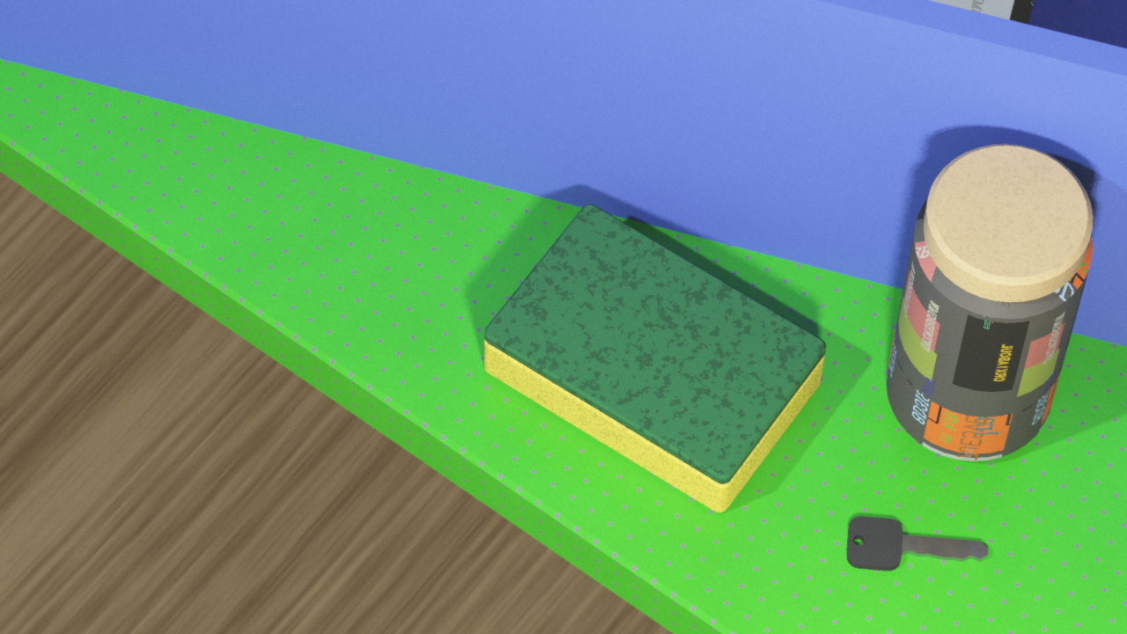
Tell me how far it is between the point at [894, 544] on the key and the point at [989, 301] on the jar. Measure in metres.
My estimate is 0.12 meters.
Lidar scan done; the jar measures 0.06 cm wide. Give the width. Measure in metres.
About 0.06 meters, going by the photo. Is 0.06 cm a typo?
